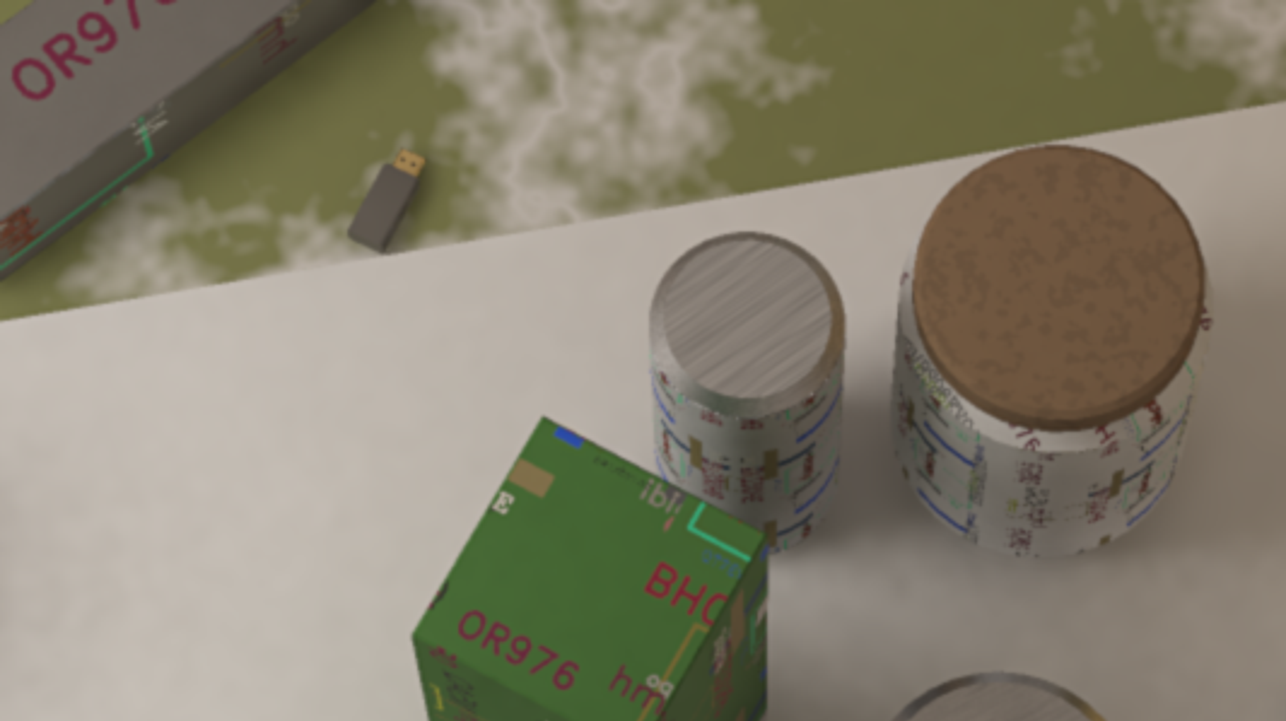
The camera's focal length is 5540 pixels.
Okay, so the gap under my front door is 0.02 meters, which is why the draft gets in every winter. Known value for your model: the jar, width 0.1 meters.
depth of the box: 1.65 meters
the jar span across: 0.1 meters
